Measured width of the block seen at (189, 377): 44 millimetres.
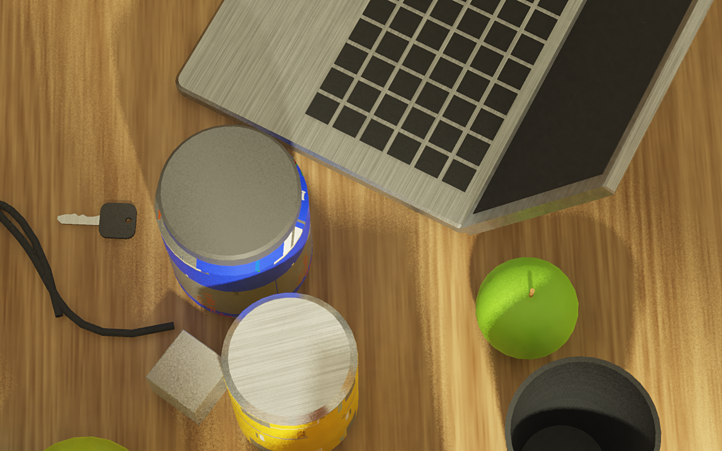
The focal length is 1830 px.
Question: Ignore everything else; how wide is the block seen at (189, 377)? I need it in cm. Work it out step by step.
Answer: Actual size ~ 4.4 cm (given)
Answer: 4.4 cm
